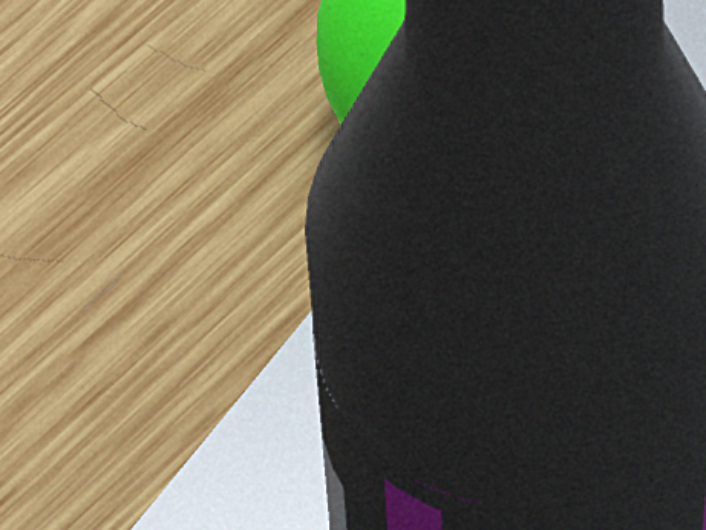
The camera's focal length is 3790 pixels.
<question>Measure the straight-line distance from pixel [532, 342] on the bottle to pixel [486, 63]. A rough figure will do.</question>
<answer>about 0.04 meters</answer>
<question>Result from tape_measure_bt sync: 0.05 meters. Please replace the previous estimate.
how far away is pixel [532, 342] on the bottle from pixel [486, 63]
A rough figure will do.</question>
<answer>0.05 meters</answer>
